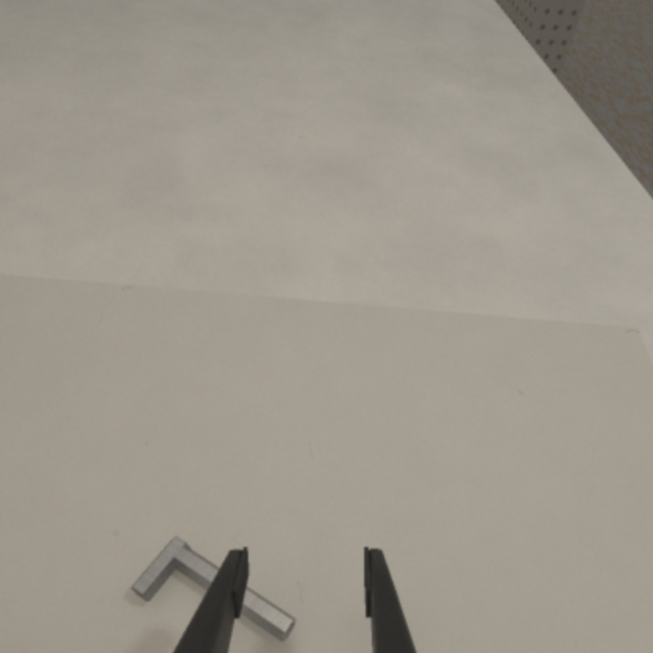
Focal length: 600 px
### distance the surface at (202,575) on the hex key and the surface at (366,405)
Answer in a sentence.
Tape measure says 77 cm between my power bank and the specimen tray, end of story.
A straight line from the surface at (202,575) on the hex key to the surface at (366,405) would be 8.9 cm long.

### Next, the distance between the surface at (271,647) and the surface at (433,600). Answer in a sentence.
From the surface at (271,647) to the surface at (433,600) it is 5.2 cm.

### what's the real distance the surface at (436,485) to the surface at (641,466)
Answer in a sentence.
From the surface at (436,485) to the surface at (641,466) it is 8.1 cm.

